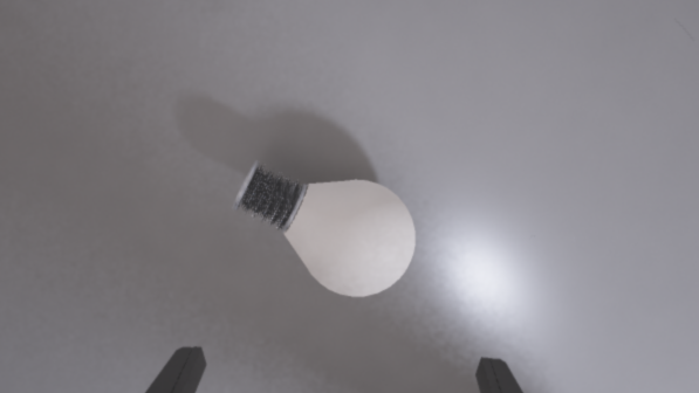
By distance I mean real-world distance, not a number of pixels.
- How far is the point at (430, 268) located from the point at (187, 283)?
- 144 millimetres
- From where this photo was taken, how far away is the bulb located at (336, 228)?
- 152 millimetres
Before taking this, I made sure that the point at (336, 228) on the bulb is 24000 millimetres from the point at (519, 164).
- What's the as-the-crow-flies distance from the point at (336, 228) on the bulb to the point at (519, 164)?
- About 117 millimetres, going by the photo. Is 24000 millimetres a typo?
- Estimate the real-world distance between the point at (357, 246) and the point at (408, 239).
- 25 millimetres
